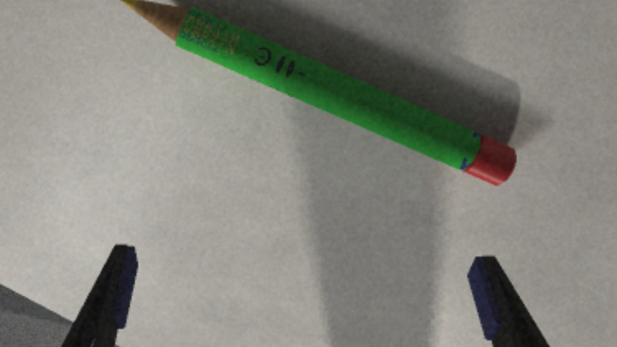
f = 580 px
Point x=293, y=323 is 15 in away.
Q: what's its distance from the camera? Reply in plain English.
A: The camera is 15 in from point x=293, y=323.
